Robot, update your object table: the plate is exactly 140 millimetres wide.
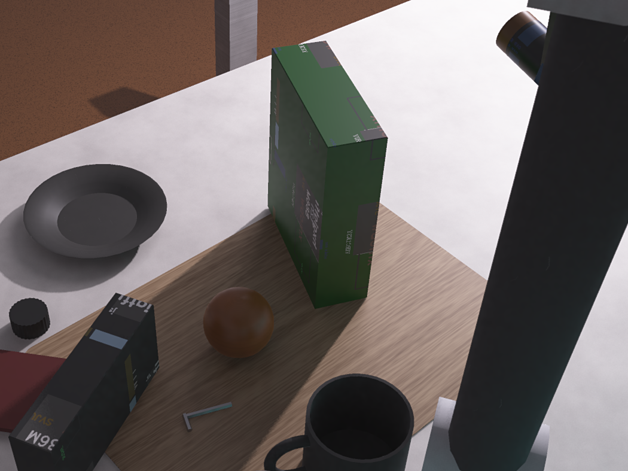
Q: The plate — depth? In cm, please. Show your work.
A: Actual size: about 14.0 cm (given)
Edge pixels: (23, 210), (166, 210)
Size in the image = 166 - 23 = 143 px
Focal length: about 960 px
Depth = focal length * actual size / size in the image = 960 * 14.0 / 143 = 94.0 cm
